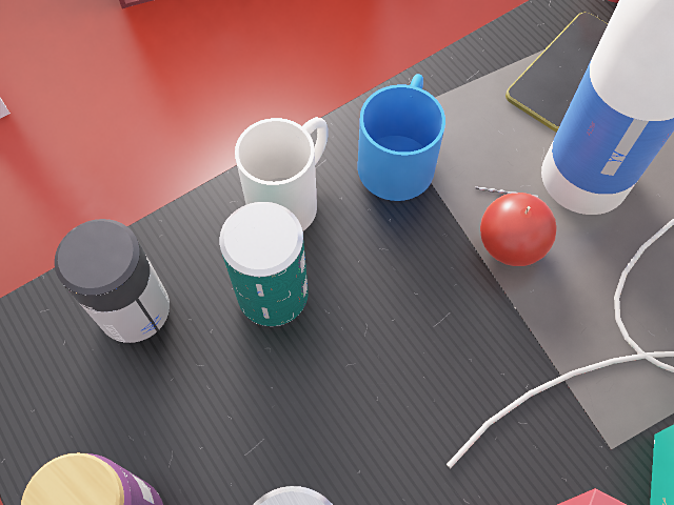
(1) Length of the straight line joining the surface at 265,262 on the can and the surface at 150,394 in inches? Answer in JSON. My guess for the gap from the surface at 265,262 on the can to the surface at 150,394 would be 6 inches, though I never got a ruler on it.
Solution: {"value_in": 7}
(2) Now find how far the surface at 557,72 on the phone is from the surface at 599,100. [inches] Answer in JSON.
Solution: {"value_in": 8.2}
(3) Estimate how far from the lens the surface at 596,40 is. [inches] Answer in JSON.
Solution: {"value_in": 31.5}
